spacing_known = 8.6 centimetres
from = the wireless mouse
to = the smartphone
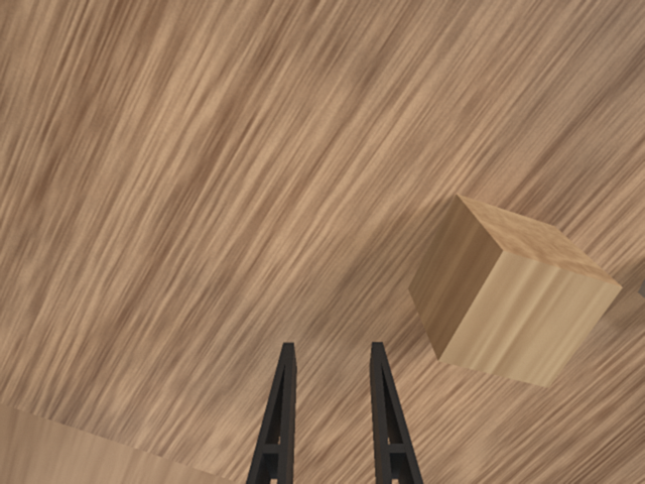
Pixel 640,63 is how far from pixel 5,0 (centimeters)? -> Somewhere around 17.8 cm.
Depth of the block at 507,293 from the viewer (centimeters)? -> 13.6 cm.
